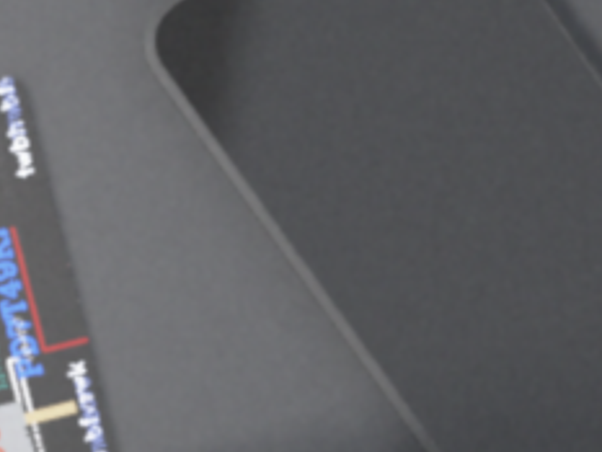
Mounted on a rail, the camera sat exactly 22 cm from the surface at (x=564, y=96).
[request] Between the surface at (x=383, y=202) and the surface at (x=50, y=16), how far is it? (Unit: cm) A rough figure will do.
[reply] 8 cm
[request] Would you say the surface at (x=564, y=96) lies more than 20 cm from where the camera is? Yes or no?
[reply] yes
